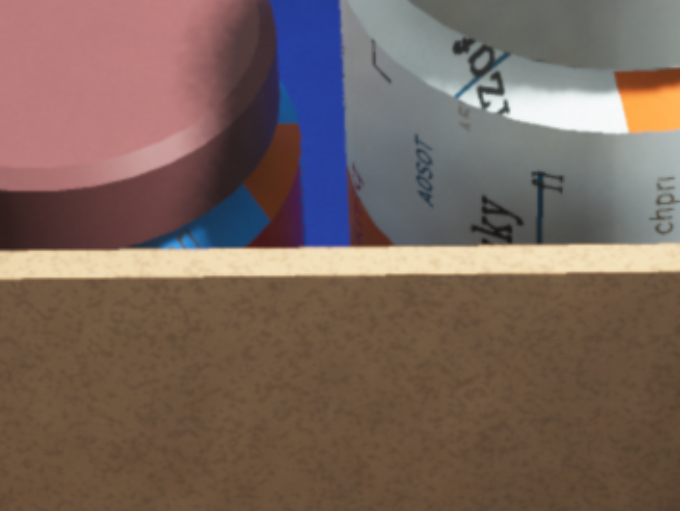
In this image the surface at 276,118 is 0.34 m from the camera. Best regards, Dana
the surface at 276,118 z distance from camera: 0.34 m
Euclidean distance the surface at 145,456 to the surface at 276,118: 0.044 m
